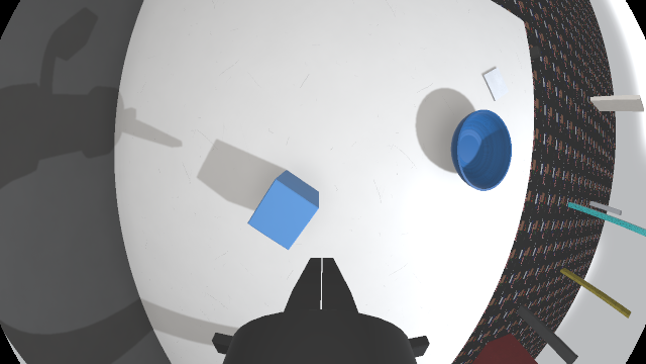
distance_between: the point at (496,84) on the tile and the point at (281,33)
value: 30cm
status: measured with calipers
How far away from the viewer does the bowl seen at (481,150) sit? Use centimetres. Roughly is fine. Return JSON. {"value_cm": 24}
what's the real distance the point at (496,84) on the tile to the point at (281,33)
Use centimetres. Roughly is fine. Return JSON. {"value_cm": 30}
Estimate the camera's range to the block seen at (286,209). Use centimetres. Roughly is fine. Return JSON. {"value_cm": 18}
